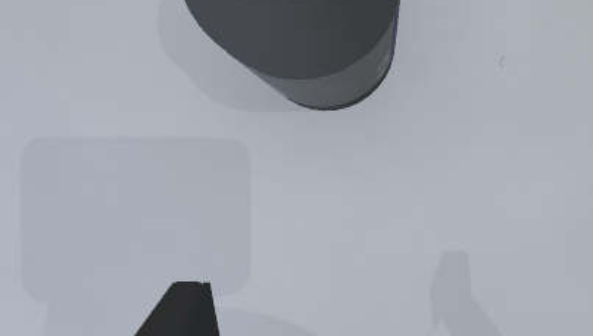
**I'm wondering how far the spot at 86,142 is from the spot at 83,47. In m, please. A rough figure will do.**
Around 0.03 meters, point to point.

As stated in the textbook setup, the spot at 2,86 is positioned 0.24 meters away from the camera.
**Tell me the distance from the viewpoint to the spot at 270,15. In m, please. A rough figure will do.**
That's 0.12 meters.

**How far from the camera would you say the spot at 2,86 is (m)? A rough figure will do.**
0.24 meters from the camera.

